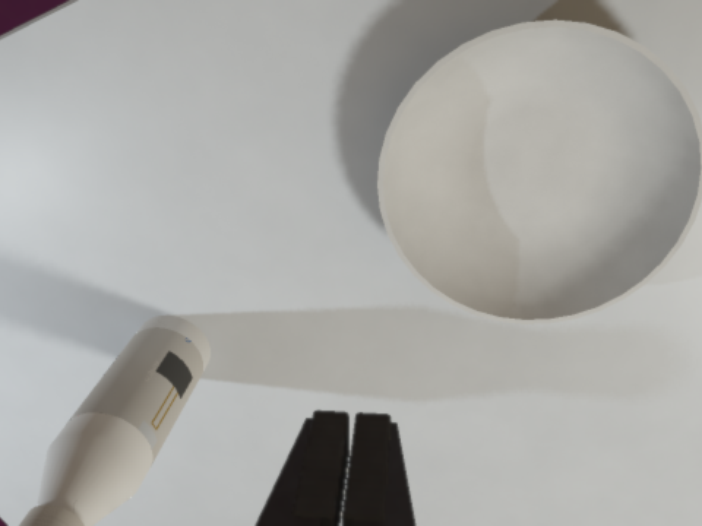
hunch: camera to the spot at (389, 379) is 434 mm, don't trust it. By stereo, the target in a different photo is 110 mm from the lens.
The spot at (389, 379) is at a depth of 455 mm.
